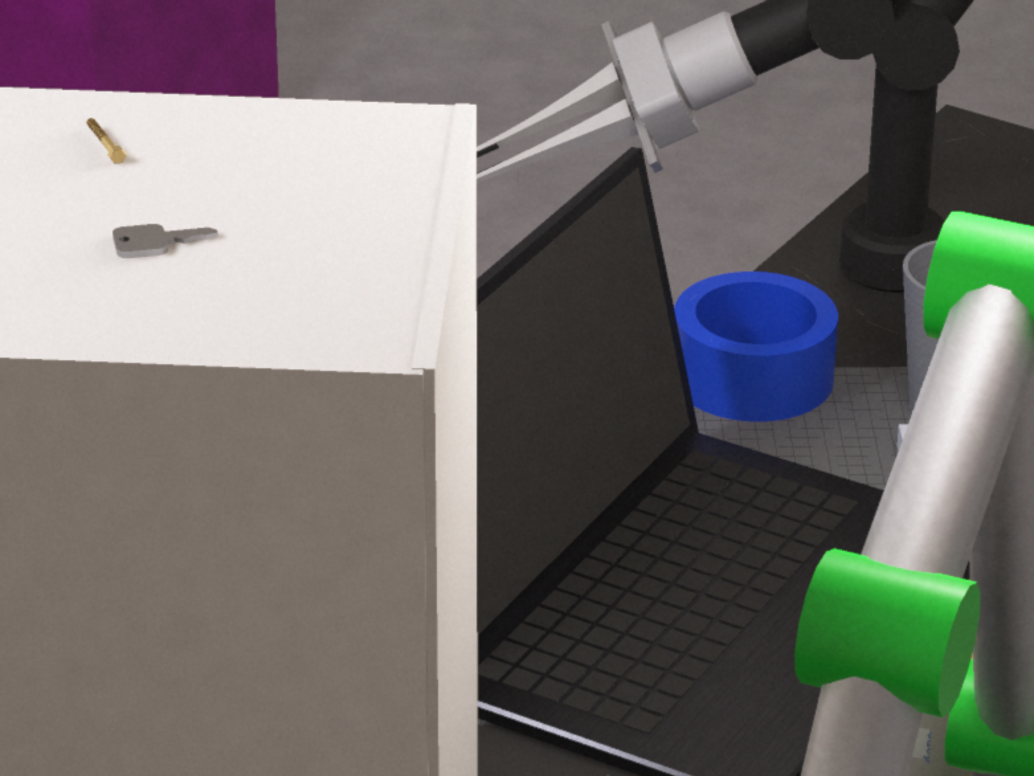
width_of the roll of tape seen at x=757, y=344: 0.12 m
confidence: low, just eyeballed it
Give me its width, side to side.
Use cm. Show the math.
Distance ≈ 225.4 cm
Edges: (682, 346), (834, 346)
Size in pixels = 834 − 682 = 152 px
Focal length ≈ 3640 px
Physical size = distance × size in pixels / focal length = 225.4 × 152 / 3640 = 9.4 cm
